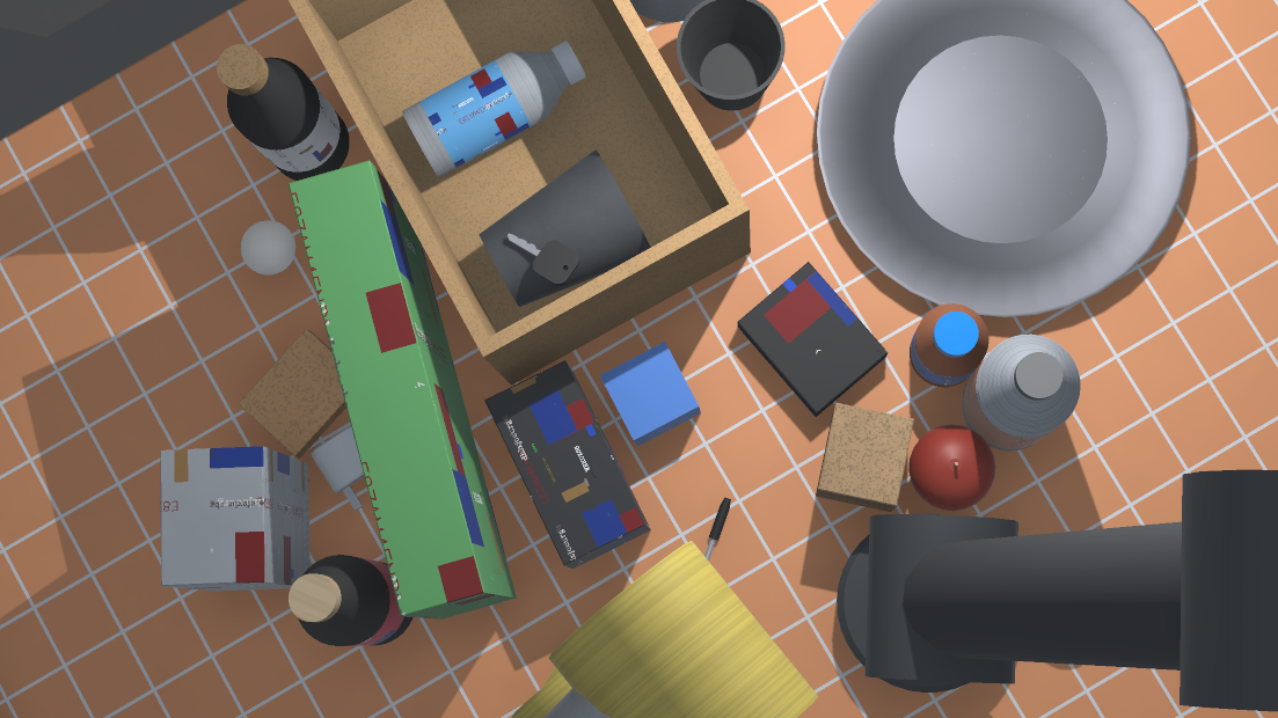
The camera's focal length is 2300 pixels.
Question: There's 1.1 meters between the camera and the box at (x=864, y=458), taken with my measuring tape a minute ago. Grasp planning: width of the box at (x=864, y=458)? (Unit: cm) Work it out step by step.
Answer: Depth ≈ 110.0 cm, as given
Opposite edges: (825, 449), (904, 465)
Apparent size = √((904 − 825)² + (465 − 449)²) = 81 px
Real size = depth × apparent size / focal length = 110.0 × 81 / 2300 = 3.9 cm
